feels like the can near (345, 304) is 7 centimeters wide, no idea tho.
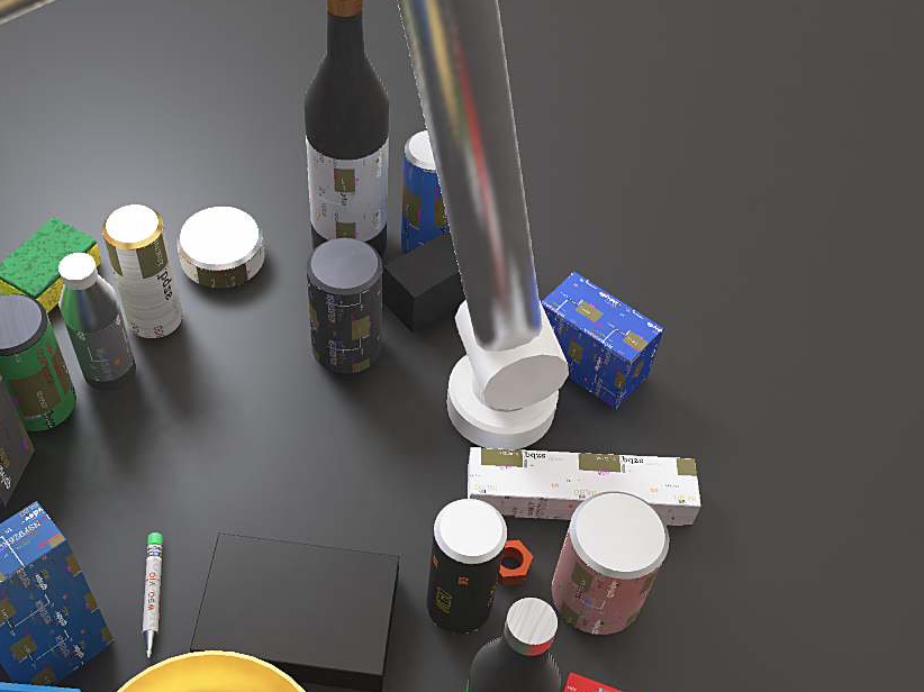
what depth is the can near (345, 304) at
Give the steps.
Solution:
Actual span ≈ 6.3 cm
Endpoints: (309, 306), (381, 306)
Span in the image = 381 - 309 = 72 px
Focal length ≈ 1130 px
Depth = focal length * actual span / span in the image = 1130 * 6.3 / 72 = 98.9 cm
